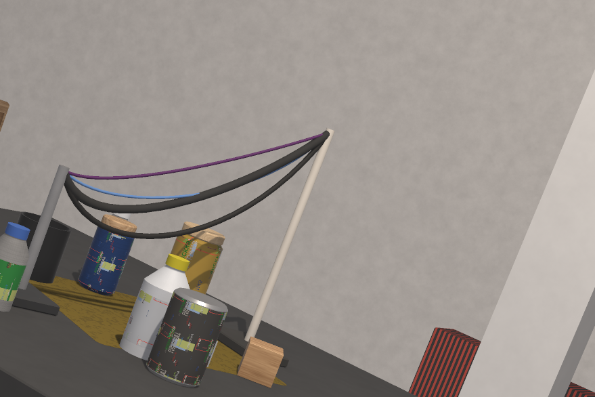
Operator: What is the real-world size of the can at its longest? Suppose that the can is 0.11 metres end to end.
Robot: 0.11 metres.
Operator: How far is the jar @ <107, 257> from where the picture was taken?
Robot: 1.8 metres.
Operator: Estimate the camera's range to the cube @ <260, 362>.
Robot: 1.63 metres.
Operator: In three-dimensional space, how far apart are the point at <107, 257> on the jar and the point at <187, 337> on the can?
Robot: 0.39 metres.
